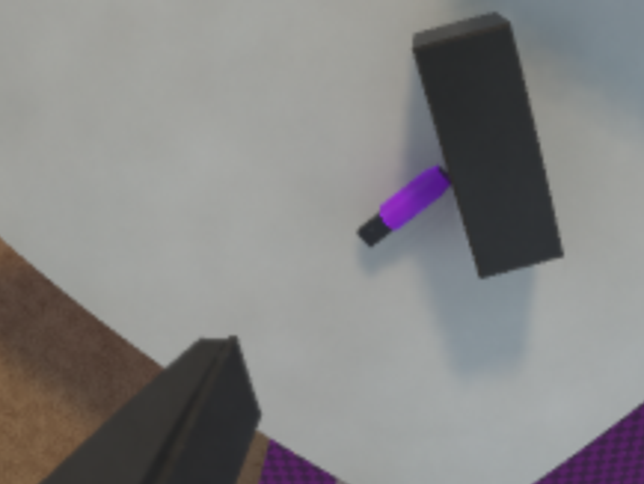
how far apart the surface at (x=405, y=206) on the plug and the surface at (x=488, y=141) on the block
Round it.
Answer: They're about 2 inches apart.
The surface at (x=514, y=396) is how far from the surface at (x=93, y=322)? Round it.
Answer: About 23 inches.
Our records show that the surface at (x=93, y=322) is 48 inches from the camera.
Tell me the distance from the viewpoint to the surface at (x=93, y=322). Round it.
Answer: The answer is 48 inches.
